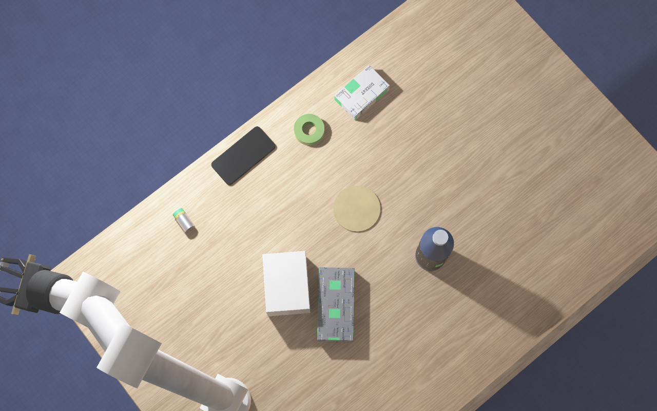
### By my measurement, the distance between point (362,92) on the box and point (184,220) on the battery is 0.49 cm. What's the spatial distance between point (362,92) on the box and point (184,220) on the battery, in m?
I think there's been a mix-up: it looks like 0.49 m, not 0.49 cm.

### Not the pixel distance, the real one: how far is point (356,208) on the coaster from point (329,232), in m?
Approx. 0.08 m

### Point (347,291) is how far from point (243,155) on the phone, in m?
Approx. 0.39 m

